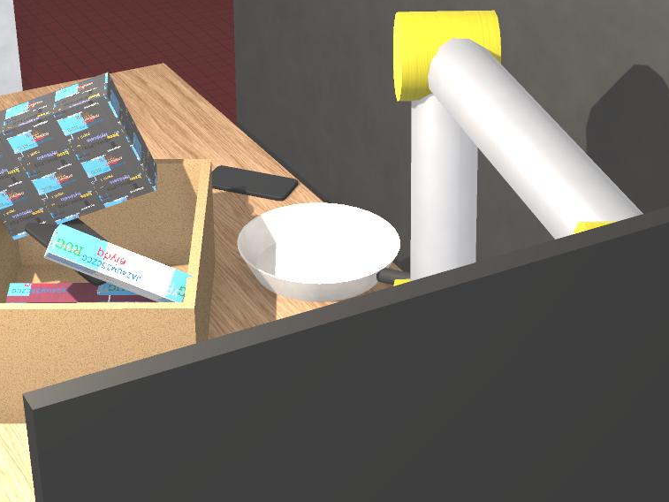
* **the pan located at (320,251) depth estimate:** 2.21m.
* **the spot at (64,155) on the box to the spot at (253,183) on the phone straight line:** 0.5m.
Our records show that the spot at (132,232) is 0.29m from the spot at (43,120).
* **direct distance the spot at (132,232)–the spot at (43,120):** 0.29m.
